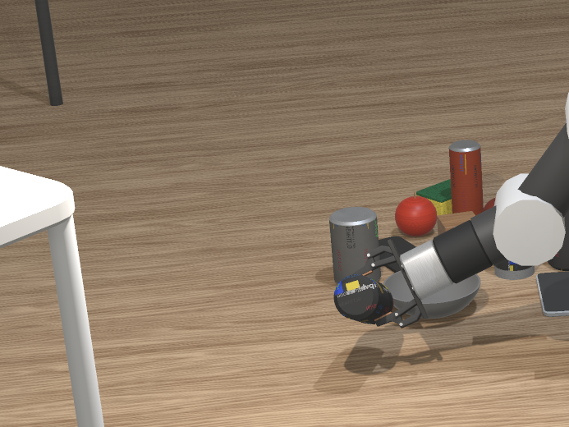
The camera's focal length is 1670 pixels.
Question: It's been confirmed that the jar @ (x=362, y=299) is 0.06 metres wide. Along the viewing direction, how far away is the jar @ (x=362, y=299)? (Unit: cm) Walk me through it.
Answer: Physical size ≈ 6.0 cm (given)
Opposite edges: (356, 320), (370, 279)
Size in the image = √((370 - 356)² + (320 - 279)²) = 43 px
Depth = focal length · physical size / size in the image = 1670 · 6.0 / 43 = 233.0 cm
